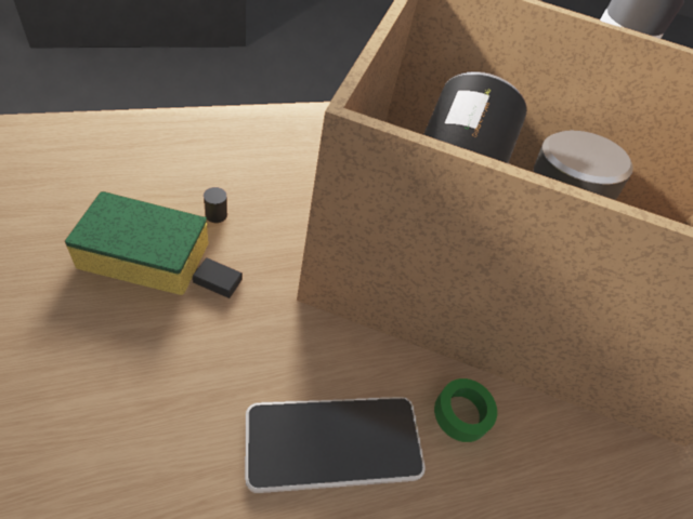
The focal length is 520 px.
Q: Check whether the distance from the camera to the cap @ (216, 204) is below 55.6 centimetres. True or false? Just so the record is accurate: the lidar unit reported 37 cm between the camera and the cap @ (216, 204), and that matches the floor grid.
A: True
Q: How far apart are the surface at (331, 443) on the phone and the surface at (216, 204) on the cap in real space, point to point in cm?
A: I get 18.4 centimetres.
